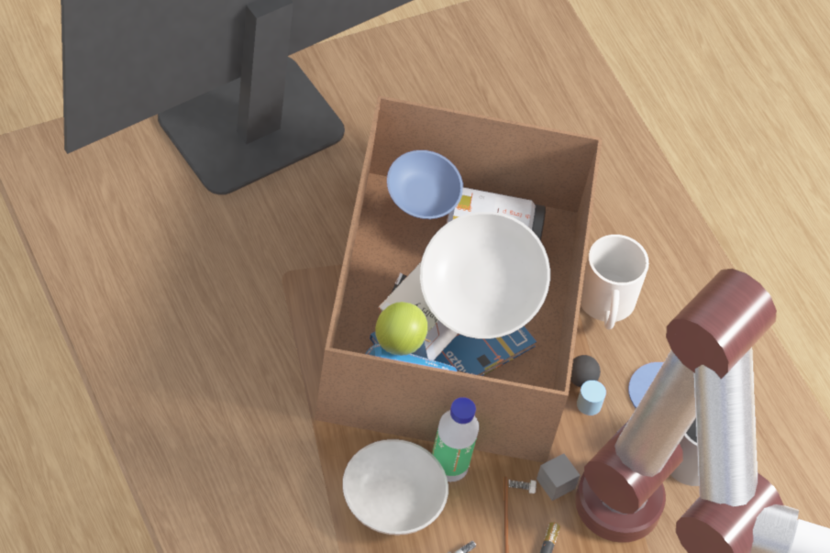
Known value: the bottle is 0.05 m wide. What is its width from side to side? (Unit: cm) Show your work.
Physical span ≈ 5.0 cm (as stated)
No estimate is needed, so the answer is 5.0 cm.
